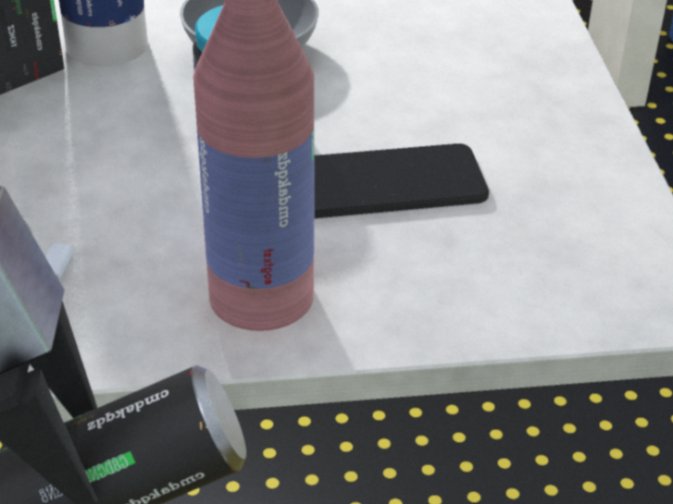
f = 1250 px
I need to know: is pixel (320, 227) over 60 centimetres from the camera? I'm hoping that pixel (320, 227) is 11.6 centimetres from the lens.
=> yes
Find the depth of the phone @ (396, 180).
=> 100.2 centimetres
